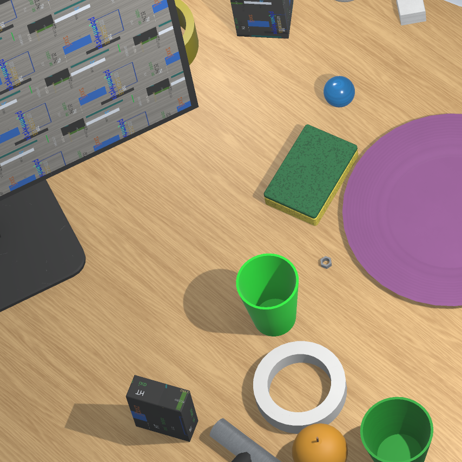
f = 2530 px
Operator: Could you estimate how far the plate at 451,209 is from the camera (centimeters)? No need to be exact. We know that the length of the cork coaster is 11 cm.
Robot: Roughly 312 cm.
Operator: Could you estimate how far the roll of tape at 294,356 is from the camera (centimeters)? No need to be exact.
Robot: Roughly 302 cm.
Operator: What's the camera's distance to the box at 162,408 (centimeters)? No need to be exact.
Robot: Roughly 293 cm.
